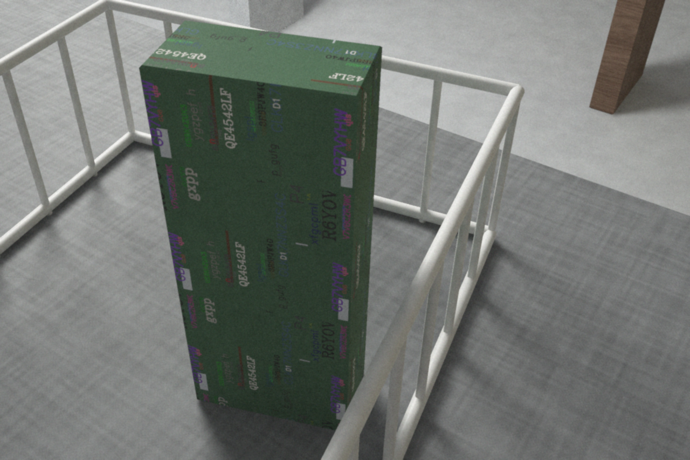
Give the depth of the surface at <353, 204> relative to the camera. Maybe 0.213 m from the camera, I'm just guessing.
Approximately 0.277 m

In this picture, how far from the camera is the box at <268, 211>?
Approximately 0.289 m

